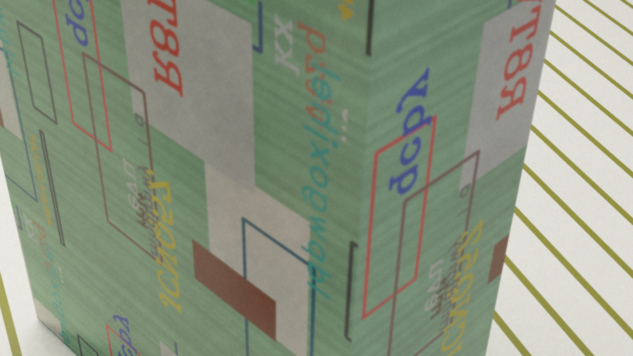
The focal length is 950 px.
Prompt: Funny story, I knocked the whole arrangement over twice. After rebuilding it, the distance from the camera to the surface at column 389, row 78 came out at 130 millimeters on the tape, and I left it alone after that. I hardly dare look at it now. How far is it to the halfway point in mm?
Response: It works out to 65 millimeters.

